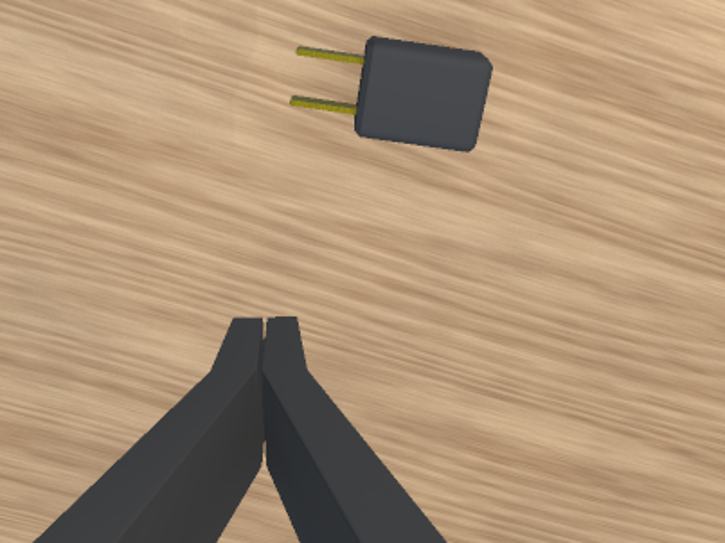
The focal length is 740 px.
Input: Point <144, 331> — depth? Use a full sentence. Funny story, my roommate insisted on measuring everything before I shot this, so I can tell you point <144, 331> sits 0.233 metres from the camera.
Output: The distance between the lens and point <144, 331> is 0.233 metres.
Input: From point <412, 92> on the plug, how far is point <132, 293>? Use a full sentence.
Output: The 3D distance between point <412, 92> on the plug and point <132, 293> comes to 0.108 metres.
